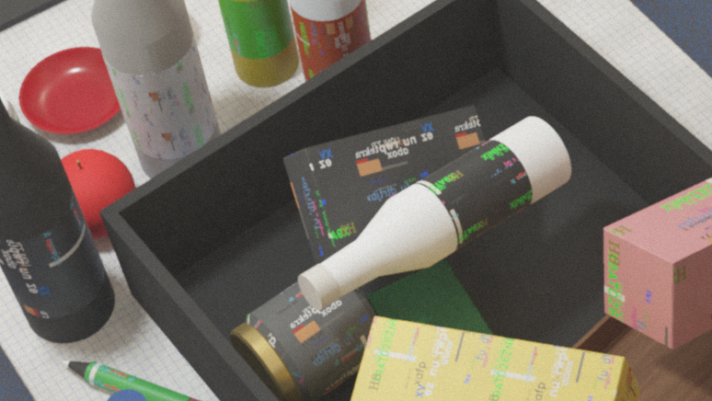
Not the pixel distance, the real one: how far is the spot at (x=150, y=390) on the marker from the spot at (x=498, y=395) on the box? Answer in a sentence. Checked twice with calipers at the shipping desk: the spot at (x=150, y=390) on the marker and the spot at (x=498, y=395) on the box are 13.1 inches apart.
The stated value is 13.1 inches.

